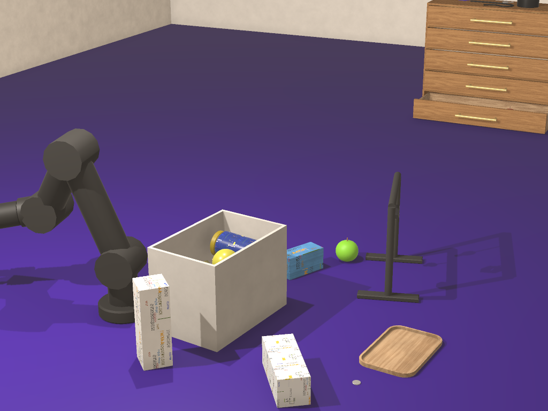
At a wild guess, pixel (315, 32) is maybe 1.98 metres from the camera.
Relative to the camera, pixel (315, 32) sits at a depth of 5.82 metres.
